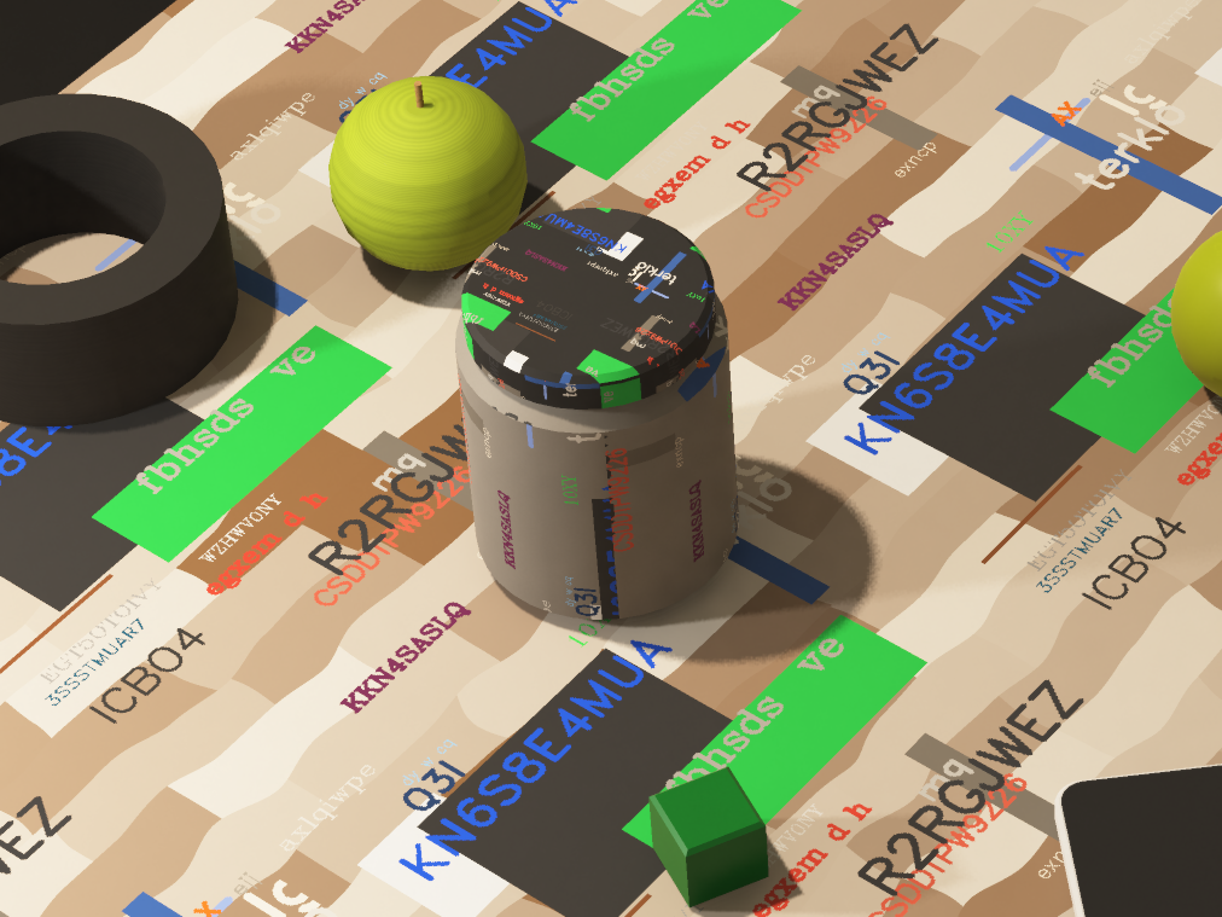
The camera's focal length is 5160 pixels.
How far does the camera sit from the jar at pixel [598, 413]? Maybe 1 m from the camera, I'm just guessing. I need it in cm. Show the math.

True size: about 8.4 cm
Opposite edges: (464, 421), (731, 405)
Size in pixels = sqrt((731 - 464)^2 + (421 - 405)^2) = 267 px
Depth = focal length * true size / size in pixels = 5160 * 8.4 / 267 = 162.3 cm
